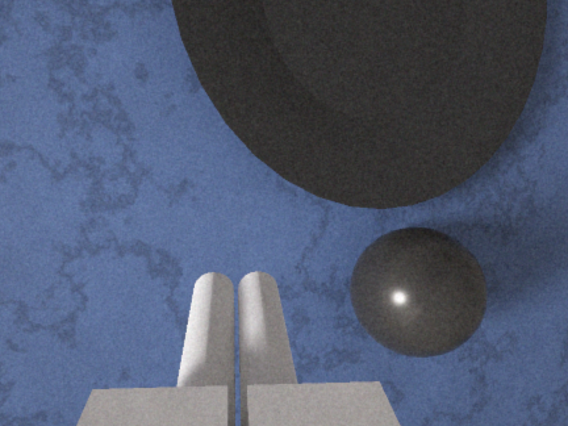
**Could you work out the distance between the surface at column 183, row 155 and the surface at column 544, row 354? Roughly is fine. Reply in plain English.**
The segment joining the surface at column 183, row 155 and the surface at column 544, row 354 has a length of 29 cm.

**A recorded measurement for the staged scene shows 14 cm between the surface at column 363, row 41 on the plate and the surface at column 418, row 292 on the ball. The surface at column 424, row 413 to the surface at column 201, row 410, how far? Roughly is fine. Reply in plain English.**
Between the surface at column 424, row 413 and the surface at column 201, row 410, the distance is 28 cm.

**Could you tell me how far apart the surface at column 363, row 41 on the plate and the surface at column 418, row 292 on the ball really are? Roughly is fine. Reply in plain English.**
The segment joining the surface at column 363, row 41 on the plate and the surface at column 418, row 292 on the ball has a length of 14 cm.

